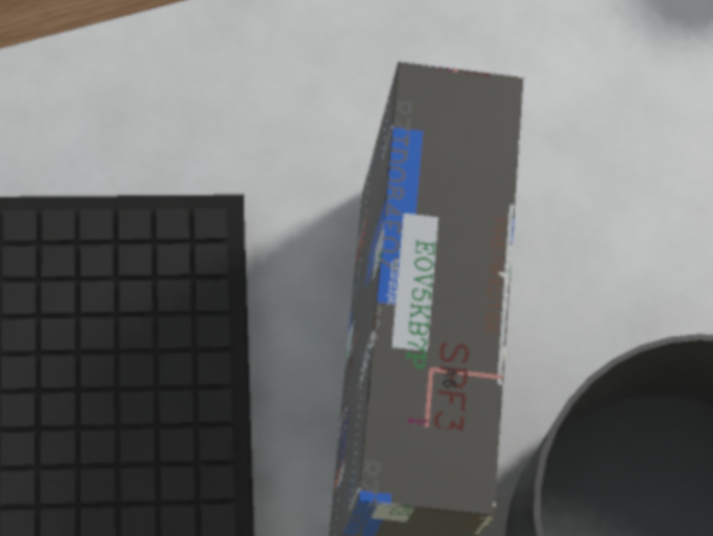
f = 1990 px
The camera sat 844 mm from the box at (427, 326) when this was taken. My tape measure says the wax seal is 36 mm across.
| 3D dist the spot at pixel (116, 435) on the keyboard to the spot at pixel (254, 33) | 234 mm |
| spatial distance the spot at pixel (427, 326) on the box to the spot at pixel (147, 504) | 195 mm |
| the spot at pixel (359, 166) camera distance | 1041 mm |
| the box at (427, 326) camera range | 844 mm |
